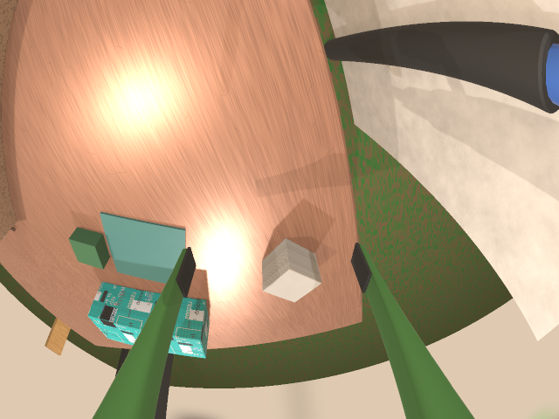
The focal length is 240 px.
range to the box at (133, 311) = 0.206 m
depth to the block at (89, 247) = 0.165 m
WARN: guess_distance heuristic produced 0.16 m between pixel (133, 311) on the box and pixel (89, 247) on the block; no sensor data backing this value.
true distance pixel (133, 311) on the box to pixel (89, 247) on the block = 0.088 m
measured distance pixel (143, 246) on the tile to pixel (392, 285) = 1.94 m
